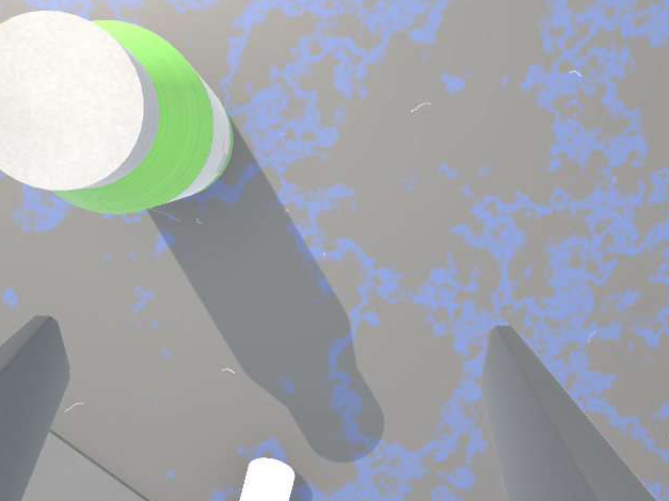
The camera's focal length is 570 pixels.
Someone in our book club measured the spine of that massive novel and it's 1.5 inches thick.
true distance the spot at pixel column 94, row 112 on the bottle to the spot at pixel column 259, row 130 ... 5 inches
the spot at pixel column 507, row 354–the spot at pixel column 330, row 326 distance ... 5 inches
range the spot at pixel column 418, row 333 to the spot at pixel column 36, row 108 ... 7 inches
